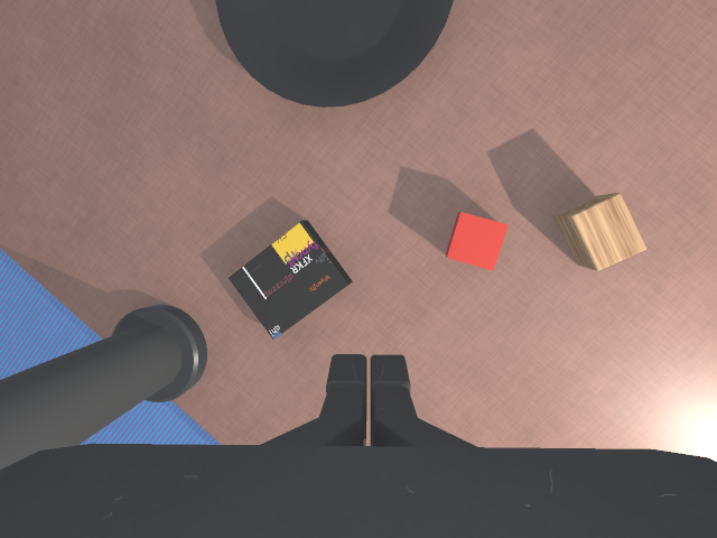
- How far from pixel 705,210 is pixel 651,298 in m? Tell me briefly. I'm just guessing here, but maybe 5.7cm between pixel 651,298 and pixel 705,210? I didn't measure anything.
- About 0.078 m, straight-line.
